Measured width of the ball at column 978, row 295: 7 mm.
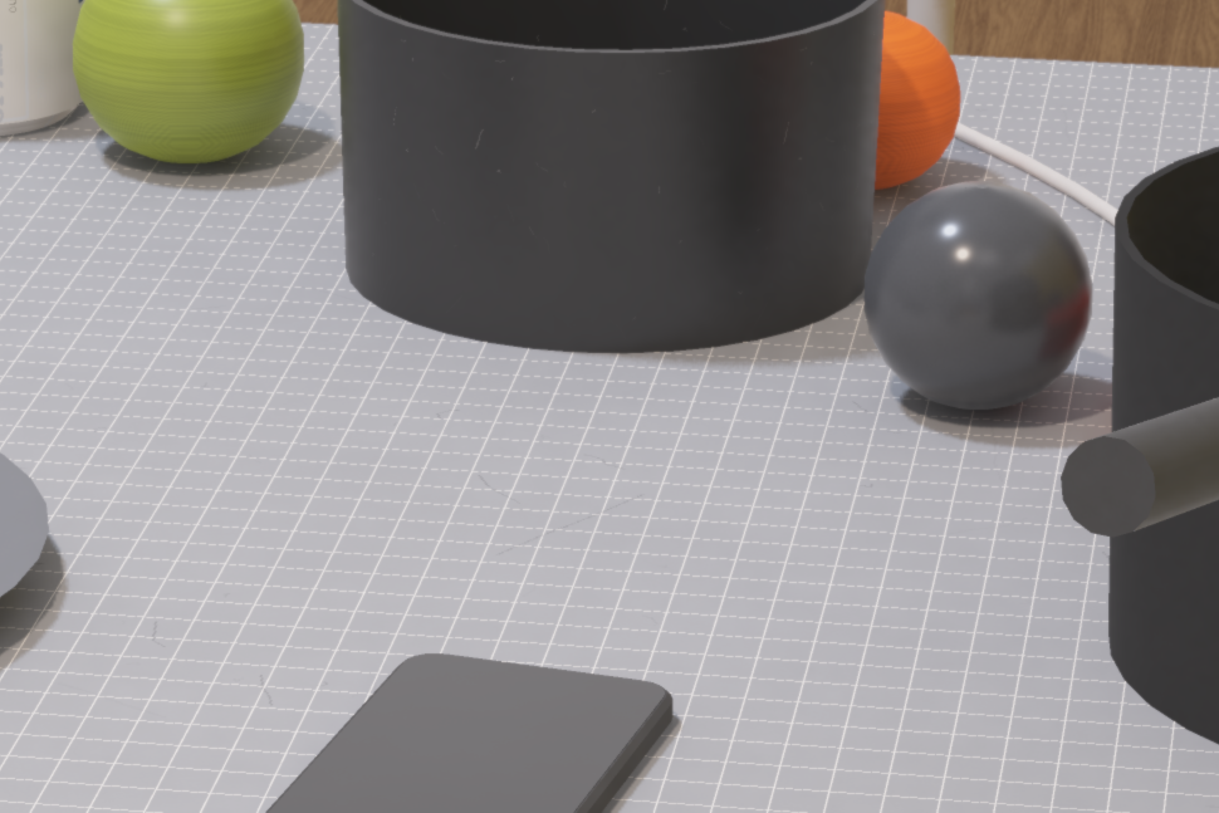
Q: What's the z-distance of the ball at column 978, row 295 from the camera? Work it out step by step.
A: 7 mm can't be right, so I'll go by the picture.
Physical size ≈ 6.5 cm
Edge pixels: (865, 295), (1092, 295)
Size in pixels = 1092 - 865 = 227 px
Focal length ≈ 5600 px
Distance from the camera = focal length × physical size / size in pixels = 5600 × 6.5 / 227 = 160.4 cm
